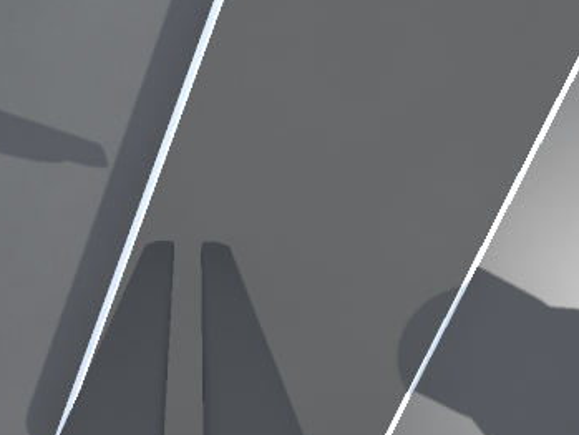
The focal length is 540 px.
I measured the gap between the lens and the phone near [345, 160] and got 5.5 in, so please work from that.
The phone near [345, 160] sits 5.5 in from the camera.
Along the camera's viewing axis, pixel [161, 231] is 5.5 in out.
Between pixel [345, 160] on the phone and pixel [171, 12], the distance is 2.3 in.
